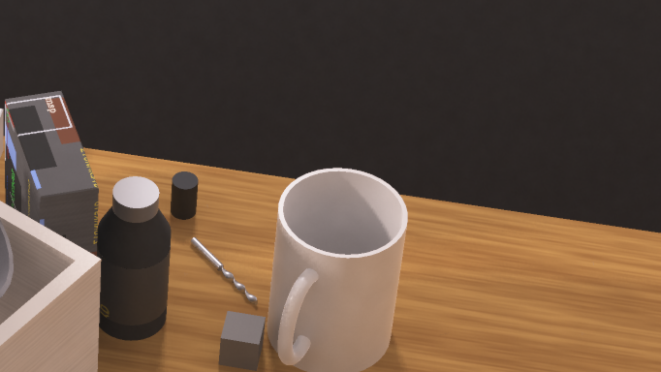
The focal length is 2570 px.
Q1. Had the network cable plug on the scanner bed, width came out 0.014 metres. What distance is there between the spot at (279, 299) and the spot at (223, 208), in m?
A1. 0.15 metres

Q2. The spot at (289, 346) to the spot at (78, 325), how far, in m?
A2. 0.16 metres

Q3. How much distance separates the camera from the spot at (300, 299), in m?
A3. 1.64 metres

